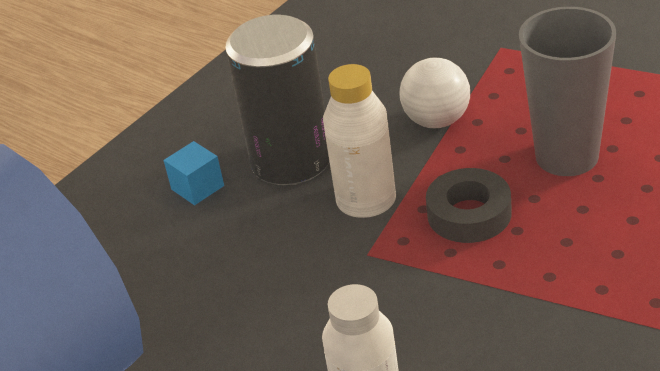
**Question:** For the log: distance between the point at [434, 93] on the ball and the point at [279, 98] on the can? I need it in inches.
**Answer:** I get 5.1 in.

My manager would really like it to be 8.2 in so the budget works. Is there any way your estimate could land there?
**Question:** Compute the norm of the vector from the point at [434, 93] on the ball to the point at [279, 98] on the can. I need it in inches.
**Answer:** Roughly 5.1 in in a straight line.

